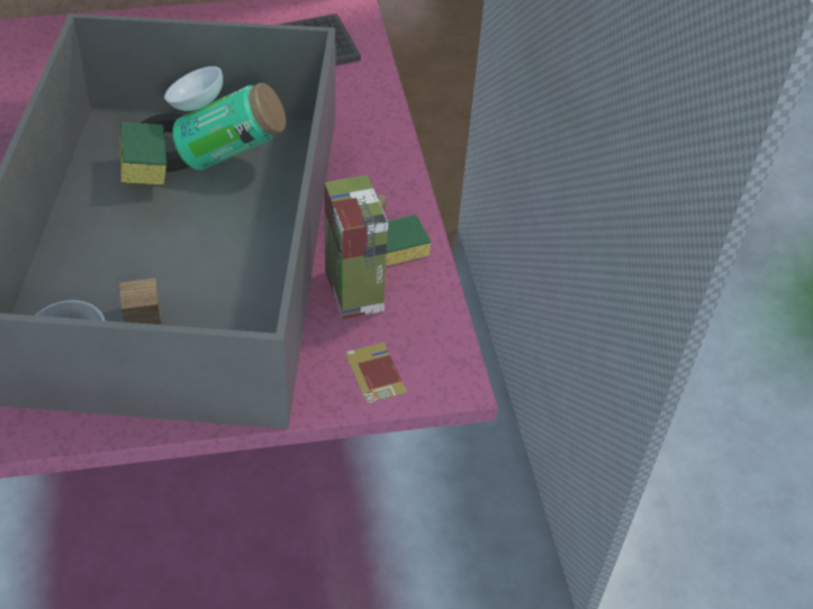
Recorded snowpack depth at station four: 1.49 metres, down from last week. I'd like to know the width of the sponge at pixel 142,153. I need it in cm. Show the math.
Distance from the camera: about 156.4 cm
Edges: (120, 153), (164, 153)
Apparent span = 164 - 120 = 44 px
Focal length: about 1090 px
Physical span = distance from the camera * apparent span / focal length = 156.4 * 44 / 1090 = 6.3 cm
